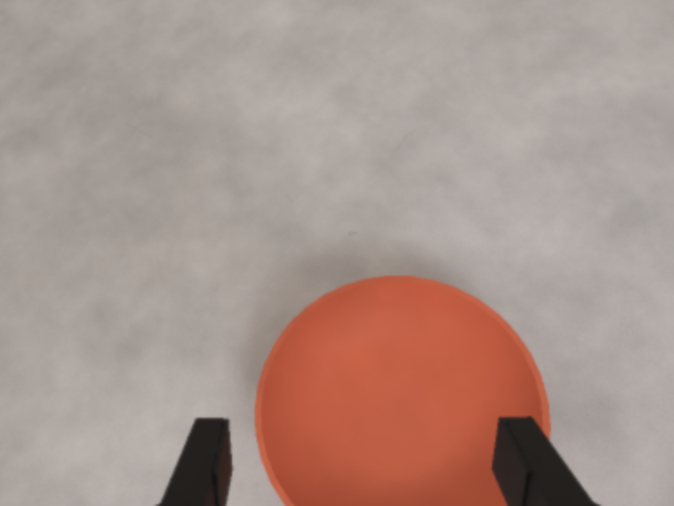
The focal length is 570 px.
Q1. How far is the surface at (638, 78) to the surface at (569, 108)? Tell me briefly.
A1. 5 cm

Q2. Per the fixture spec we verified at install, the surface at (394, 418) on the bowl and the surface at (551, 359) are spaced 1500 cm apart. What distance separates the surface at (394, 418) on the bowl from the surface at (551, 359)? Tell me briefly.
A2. I think there's been a mix-up: it looks like 8 cm, not 1500 cm.

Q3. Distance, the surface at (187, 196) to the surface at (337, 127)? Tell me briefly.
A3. About 10 cm.

